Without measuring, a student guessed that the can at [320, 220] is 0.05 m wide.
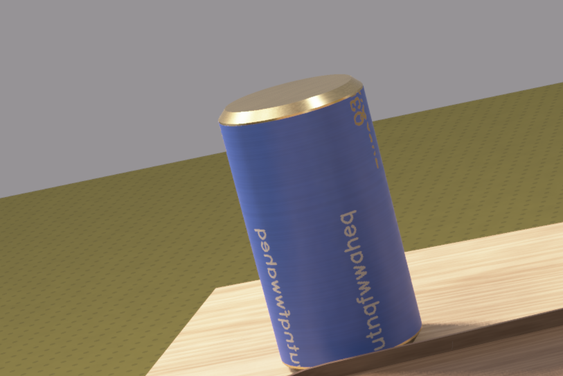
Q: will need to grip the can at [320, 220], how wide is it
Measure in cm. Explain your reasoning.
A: Depth: about 95.1 cm
Endpoints: (249, 237), (391, 202)
Size in the image = sqrt((391 - 249)^2 + (237 - 202)^2) = 146 px
Focal length: about 2150 px
True size = depth * size in the image / focal length = 95.1 * 146 / 2150 = 6.5 cm
